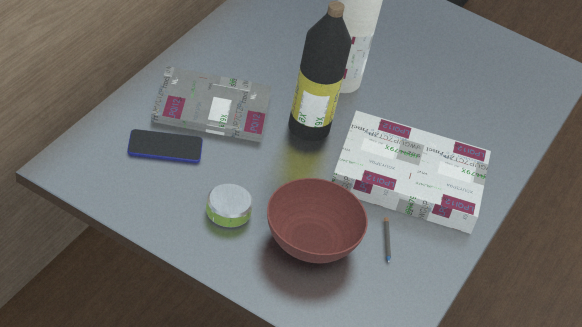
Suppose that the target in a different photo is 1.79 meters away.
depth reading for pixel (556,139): 3.12 meters.
